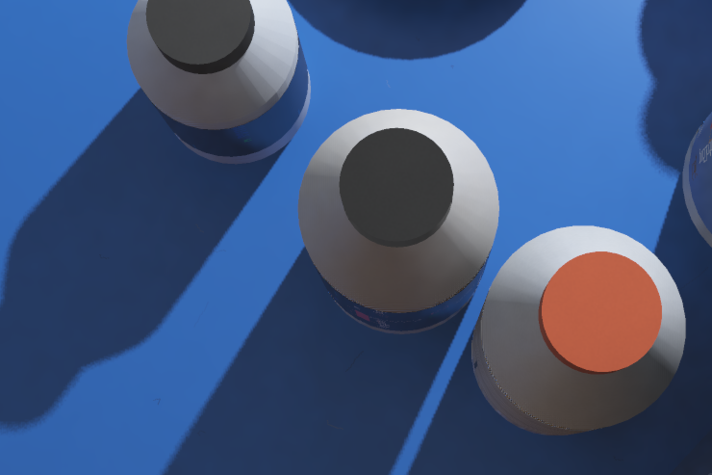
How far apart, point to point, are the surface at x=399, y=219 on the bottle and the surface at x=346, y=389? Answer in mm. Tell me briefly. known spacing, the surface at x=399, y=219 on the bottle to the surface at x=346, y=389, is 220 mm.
From what you told me, 220 mm.
